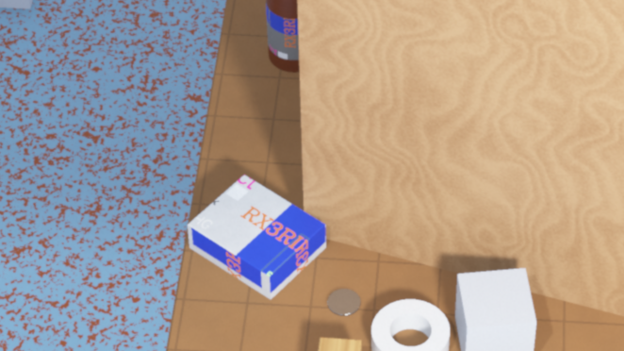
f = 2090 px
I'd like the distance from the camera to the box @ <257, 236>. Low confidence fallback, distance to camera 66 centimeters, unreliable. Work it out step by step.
Actual span ≈ 9.0 cm
Opposite edges: (209, 205), (305, 266)
Span in the image = sqrt((305 - 209)^2 + (266 - 205)^2) = 114 px
Depth = focal length * actual span / span in the image = 2090 * 9.0 / 114 = 165.0 cm
